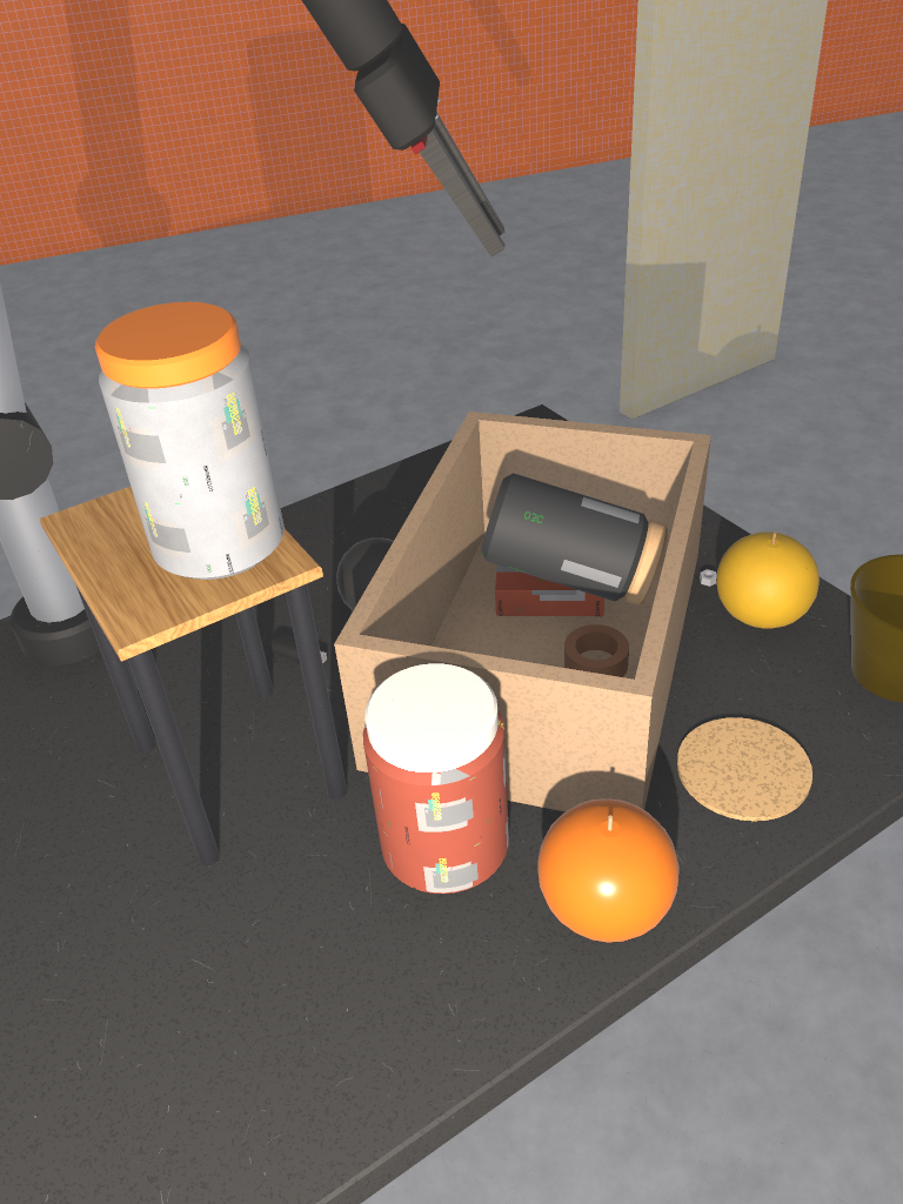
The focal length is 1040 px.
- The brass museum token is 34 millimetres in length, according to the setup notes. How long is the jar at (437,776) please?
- My estimate is 142 millimetres.
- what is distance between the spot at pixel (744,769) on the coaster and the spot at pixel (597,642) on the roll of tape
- ~154 millimetres
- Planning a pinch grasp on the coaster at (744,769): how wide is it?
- roughly 90 millimetres
